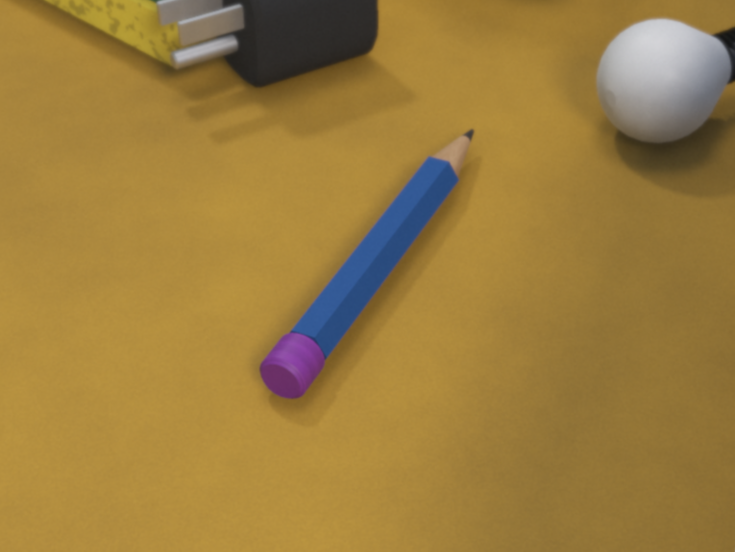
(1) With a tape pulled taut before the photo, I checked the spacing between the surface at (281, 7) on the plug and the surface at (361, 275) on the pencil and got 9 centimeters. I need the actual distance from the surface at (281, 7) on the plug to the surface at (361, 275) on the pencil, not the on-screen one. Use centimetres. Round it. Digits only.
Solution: 9
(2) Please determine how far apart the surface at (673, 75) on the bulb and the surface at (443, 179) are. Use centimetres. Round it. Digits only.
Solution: 6
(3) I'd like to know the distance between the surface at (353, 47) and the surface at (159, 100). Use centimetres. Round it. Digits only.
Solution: 5
